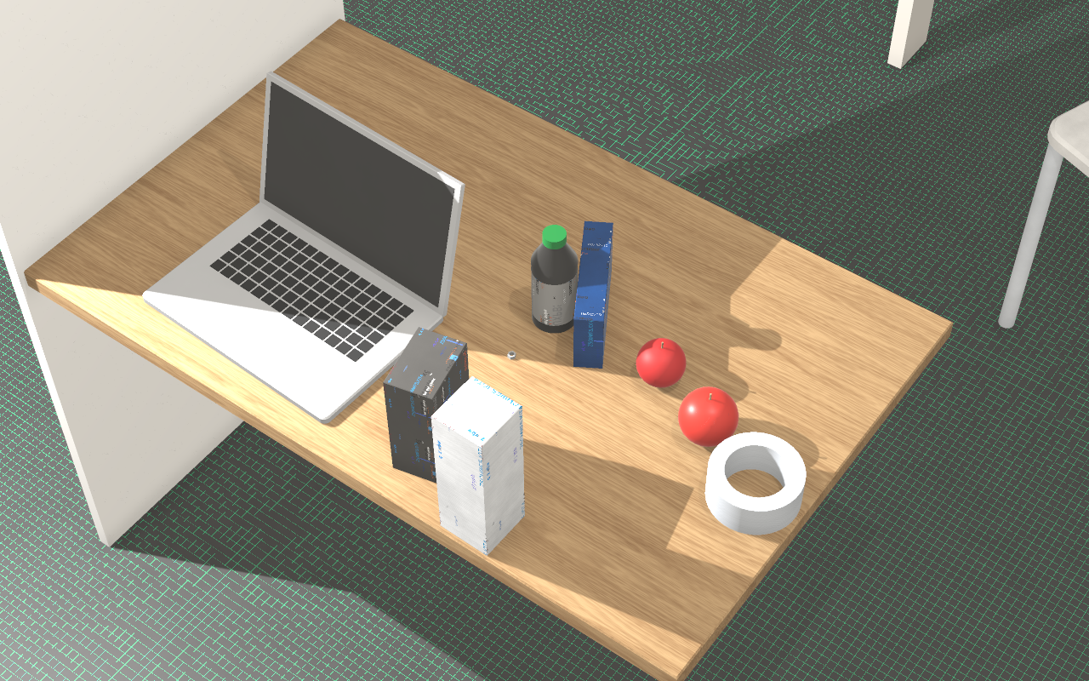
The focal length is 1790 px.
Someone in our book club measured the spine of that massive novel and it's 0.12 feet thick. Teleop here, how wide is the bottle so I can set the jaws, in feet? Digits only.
0.2
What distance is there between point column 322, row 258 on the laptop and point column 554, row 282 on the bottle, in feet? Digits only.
1.1
